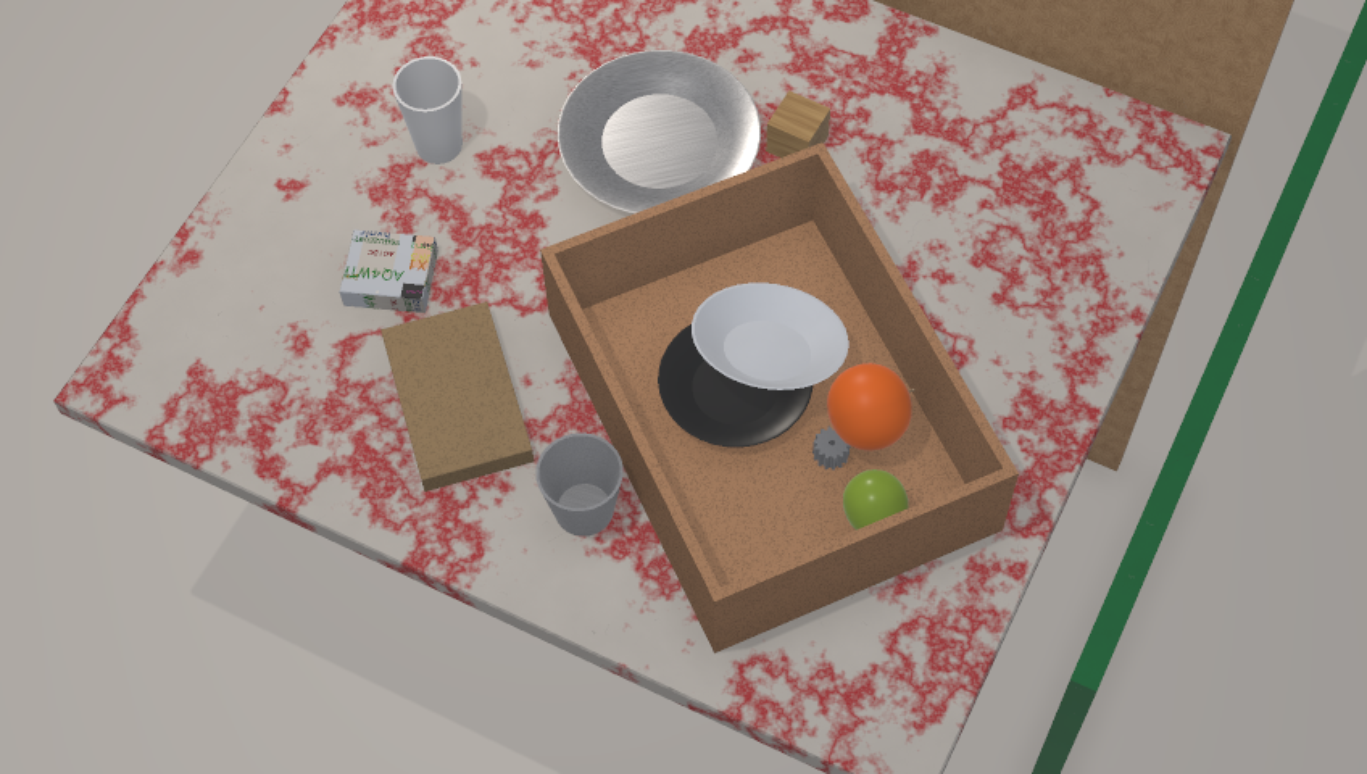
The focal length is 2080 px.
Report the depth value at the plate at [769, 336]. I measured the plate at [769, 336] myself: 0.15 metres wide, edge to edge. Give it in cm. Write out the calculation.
Physical size = 15.0 cm (given)
Opposite edges: (692, 336), (847, 336)
Size in pixels = 847 - 692 = 155 px
Distance = focal length * physical size / size in pixels = 2080 * 15.0 / 155 = 201.3 cm
